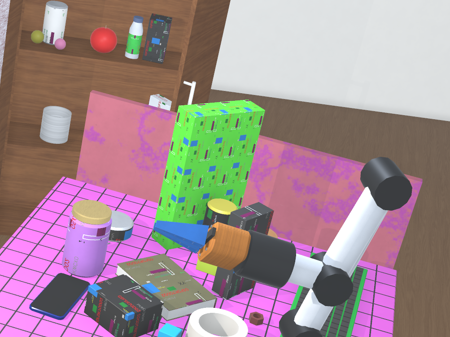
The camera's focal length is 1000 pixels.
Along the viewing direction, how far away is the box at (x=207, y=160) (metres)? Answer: 2.1 m
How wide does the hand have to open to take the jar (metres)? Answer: 0.08 m
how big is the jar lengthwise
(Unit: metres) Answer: 0.15 m
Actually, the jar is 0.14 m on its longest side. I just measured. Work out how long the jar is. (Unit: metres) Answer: 0.14 m
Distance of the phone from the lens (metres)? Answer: 1.75 m
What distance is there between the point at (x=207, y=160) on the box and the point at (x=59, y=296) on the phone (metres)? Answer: 0.4 m
